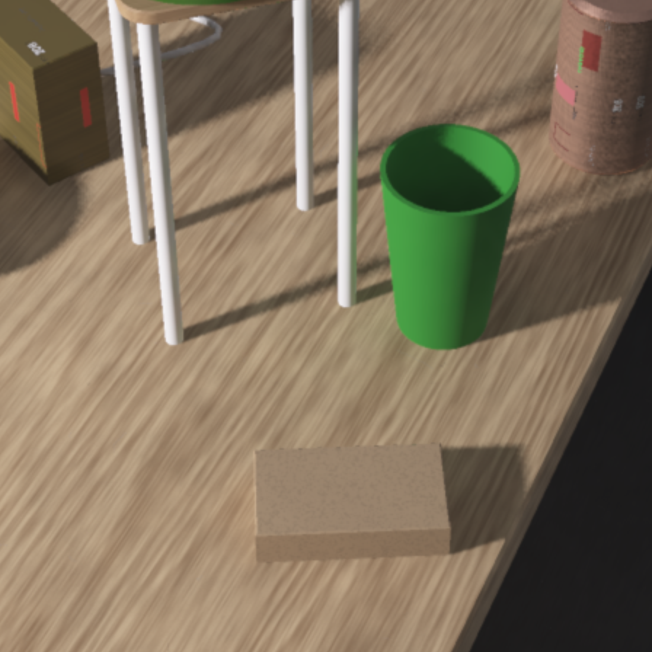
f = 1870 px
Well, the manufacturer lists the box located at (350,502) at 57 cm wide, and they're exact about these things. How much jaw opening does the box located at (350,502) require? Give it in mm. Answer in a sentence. Roughly 57 millimetres. The 57 cm figure must have the wrong number or unit.
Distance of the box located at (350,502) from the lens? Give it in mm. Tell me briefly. Roughly 925 millimetres from the viewpoint.
